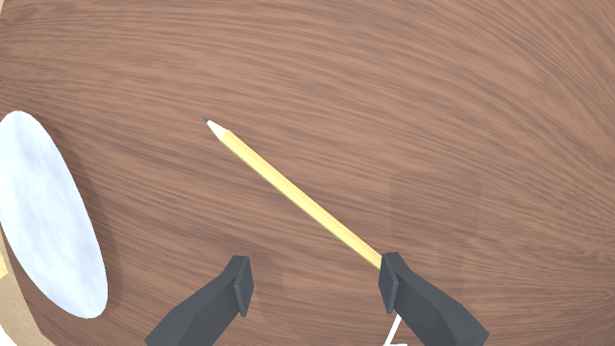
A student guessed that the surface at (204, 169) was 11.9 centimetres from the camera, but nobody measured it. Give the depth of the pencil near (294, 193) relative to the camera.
about 13 centimetres
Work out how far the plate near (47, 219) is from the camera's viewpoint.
about 14.9 centimetres
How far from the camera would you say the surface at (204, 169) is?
about 13.6 centimetres
